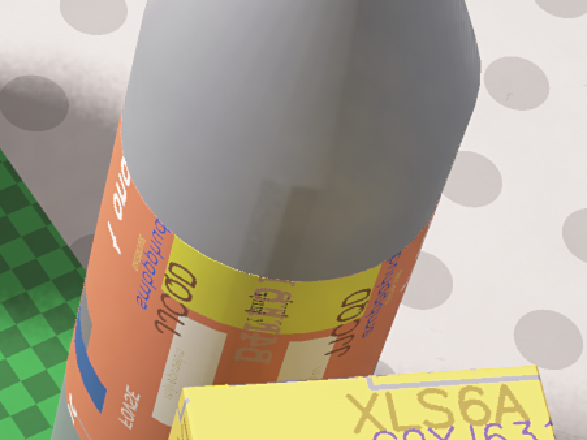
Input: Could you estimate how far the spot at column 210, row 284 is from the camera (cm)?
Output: 66.9 cm.
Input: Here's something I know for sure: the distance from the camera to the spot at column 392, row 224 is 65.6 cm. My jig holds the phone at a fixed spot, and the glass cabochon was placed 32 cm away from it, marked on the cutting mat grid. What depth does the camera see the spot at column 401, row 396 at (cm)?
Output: 64.2 cm.
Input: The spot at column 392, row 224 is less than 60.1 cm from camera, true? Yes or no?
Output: No.
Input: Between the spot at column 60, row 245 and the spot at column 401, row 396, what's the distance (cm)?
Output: 21.9 cm.
